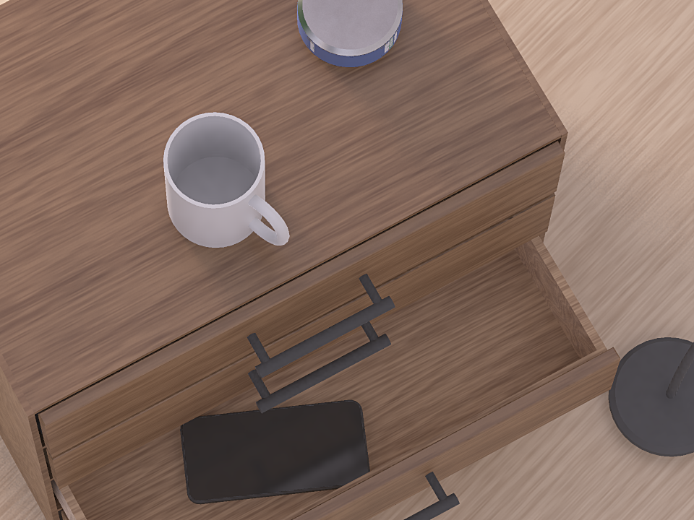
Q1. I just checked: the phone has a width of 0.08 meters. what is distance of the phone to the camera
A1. 3.39 meters.

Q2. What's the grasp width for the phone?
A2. 0.08 meters.

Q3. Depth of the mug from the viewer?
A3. 3.12 meters.

